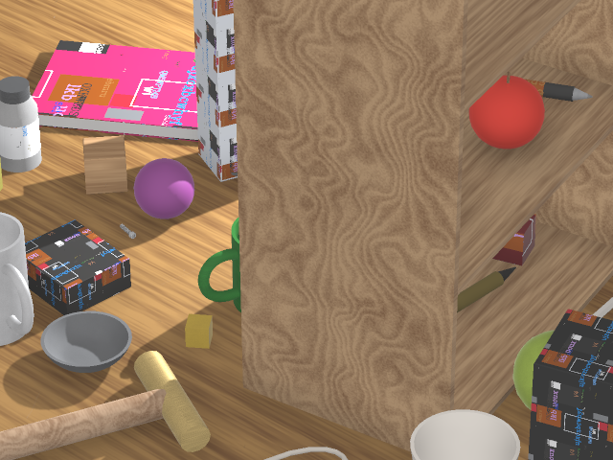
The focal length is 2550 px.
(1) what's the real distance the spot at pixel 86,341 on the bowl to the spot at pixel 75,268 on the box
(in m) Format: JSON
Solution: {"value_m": 0.08}
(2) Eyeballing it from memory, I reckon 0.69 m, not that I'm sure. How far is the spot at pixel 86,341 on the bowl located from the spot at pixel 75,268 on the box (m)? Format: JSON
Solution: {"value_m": 0.08}
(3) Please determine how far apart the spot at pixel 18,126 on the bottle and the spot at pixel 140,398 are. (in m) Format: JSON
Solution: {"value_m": 0.4}
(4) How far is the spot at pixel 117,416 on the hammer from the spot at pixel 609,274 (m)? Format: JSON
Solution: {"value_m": 0.48}
